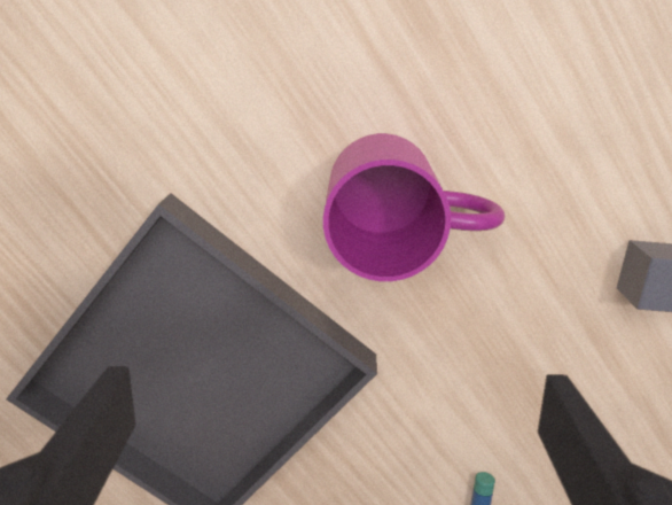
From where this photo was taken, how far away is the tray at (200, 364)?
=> ~451 millimeters
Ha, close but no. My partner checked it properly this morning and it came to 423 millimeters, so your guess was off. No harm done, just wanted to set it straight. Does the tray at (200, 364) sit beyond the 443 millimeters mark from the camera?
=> no
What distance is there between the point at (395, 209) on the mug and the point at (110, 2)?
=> ~202 millimeters
